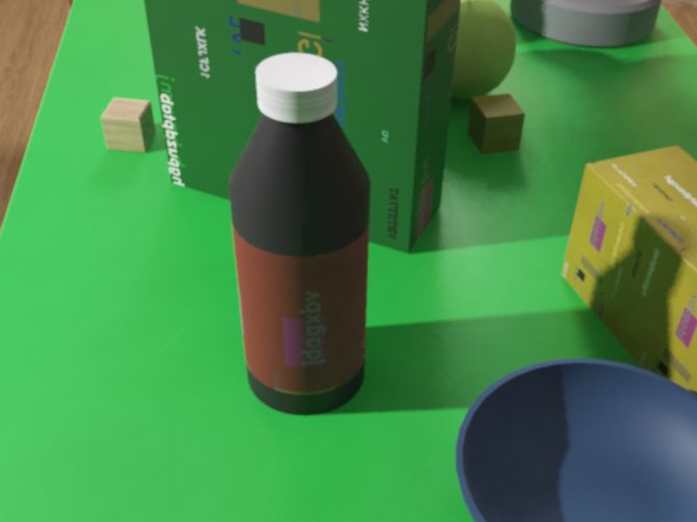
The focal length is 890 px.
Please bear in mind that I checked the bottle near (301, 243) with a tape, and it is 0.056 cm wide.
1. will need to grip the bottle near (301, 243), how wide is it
0.056 cm can't be right. It looks like about 0.056m.
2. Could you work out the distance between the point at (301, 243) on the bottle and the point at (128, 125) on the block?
Approximately 0.272m.
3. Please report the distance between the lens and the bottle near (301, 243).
Somewhere near 0.352m.
